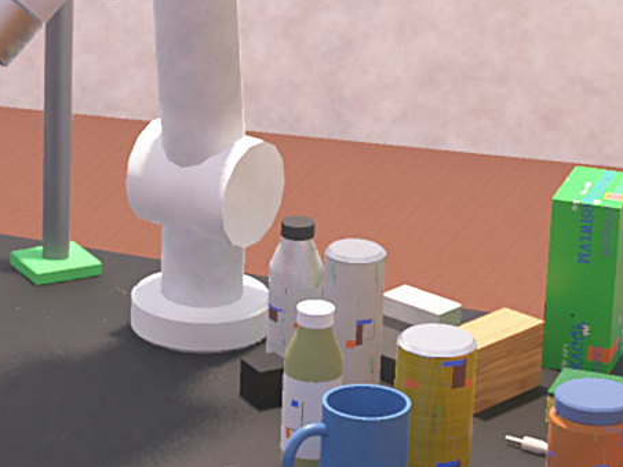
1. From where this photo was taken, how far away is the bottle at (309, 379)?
Approximately 2.89 meters
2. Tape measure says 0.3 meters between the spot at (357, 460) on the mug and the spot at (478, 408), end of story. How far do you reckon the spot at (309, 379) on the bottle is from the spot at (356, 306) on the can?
Approximately 0.17 meters
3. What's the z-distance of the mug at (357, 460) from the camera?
Approximately 2.81 meters
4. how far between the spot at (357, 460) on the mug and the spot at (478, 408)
0.3 meters
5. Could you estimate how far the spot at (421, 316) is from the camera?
Approximately 3.26 meters
